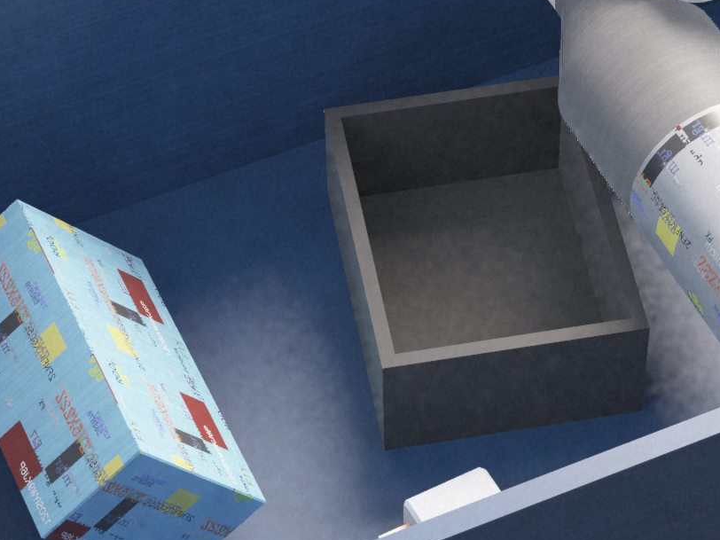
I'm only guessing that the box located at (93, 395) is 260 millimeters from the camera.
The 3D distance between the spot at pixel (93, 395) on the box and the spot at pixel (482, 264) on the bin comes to 263 millimeters.
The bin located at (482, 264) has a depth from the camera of 1510 millimeters.
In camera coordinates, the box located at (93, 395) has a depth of 1331 millimeters.
